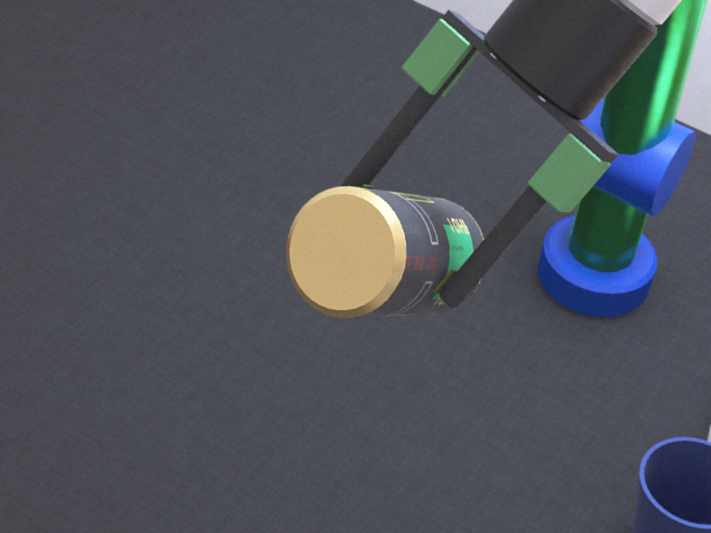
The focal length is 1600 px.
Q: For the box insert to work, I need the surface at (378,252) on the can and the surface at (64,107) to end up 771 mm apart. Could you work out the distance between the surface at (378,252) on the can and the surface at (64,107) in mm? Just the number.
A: 691
